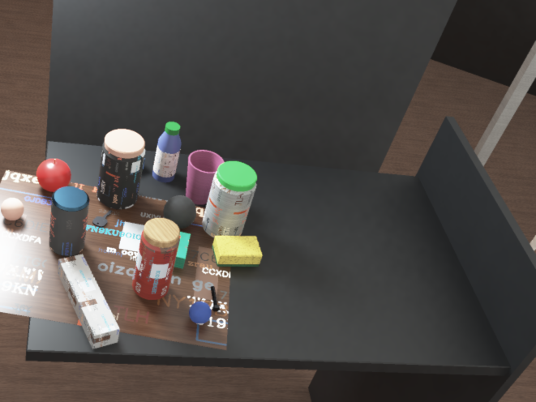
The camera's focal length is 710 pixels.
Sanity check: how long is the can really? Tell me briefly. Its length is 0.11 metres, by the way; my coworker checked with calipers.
The span of the can along its longest direction is 0.11 metres.

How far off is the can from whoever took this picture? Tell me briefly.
In camera coordinates, the can has a depth of 1.04 metres.

